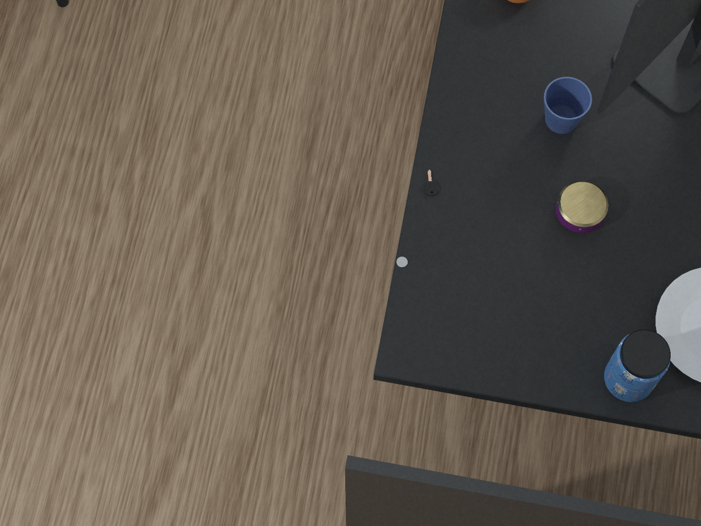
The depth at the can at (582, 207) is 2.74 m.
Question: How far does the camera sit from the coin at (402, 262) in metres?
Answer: 2.74 m

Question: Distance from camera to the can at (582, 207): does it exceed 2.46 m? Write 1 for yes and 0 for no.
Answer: 1

